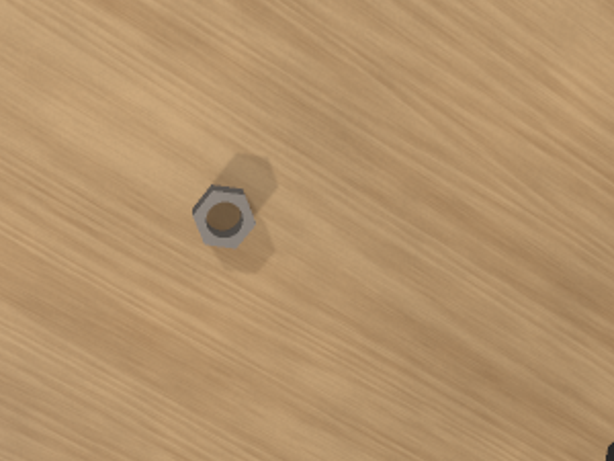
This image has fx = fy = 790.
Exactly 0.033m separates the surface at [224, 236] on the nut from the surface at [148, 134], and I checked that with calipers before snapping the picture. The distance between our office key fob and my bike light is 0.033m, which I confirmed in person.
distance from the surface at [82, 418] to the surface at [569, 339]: 0.143m.
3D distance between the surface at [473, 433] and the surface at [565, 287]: 0.051m.
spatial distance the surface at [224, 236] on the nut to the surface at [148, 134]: 0.033m.
